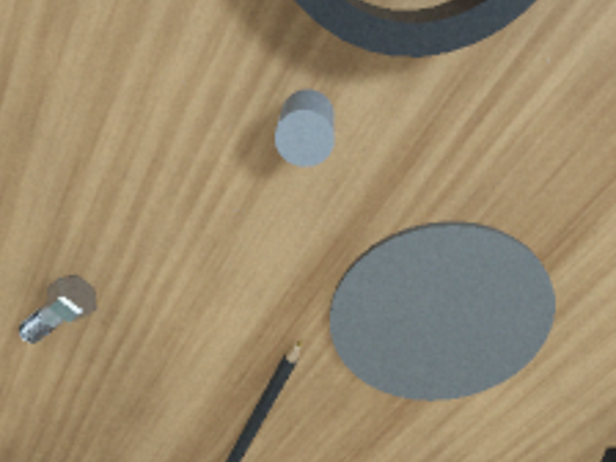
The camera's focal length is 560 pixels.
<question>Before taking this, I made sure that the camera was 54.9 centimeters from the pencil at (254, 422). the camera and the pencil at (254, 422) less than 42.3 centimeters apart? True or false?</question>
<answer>False.</answer>
